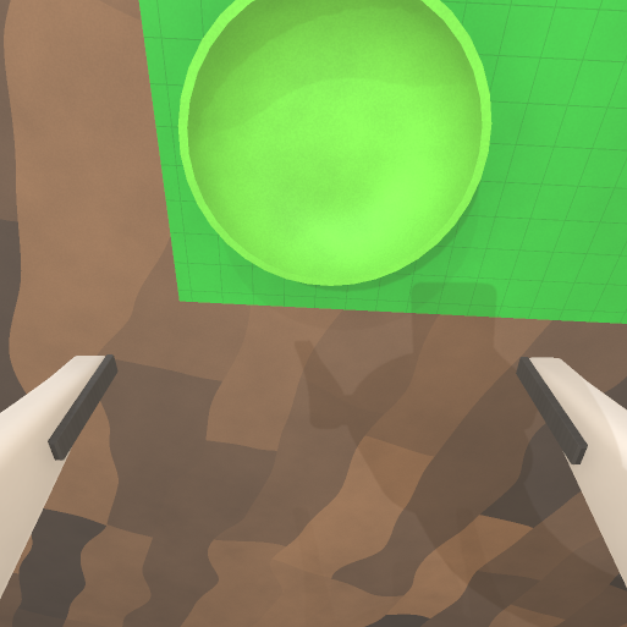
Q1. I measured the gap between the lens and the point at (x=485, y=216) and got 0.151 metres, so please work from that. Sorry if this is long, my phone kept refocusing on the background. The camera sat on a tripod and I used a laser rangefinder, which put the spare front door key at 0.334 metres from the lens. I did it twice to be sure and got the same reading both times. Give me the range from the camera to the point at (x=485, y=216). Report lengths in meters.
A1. 0.151

